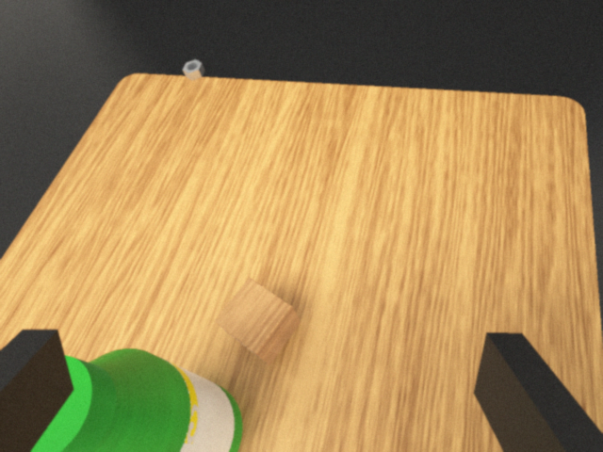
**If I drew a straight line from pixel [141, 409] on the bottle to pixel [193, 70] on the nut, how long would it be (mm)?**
310

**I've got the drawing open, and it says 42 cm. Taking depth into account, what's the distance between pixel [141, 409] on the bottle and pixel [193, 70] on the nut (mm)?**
420

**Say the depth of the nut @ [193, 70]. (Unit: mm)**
497

